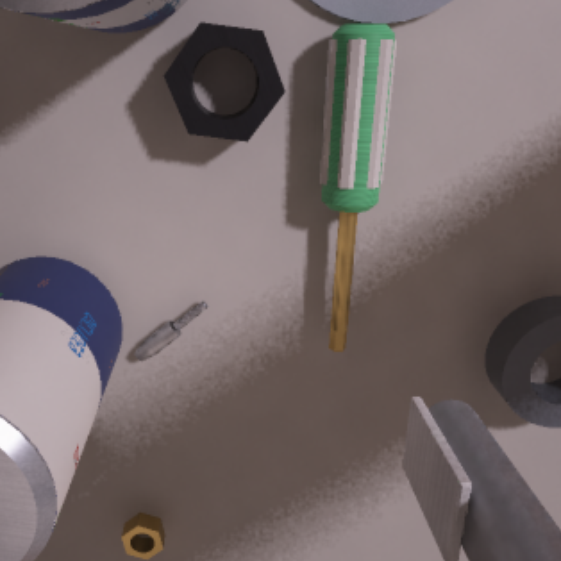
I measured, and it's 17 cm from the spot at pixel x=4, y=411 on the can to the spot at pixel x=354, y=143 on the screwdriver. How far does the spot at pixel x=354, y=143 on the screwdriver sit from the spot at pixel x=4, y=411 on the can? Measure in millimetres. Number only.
170
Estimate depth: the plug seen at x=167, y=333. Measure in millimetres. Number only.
297
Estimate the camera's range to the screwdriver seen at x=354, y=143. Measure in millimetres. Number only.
257
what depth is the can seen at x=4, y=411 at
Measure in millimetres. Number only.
170
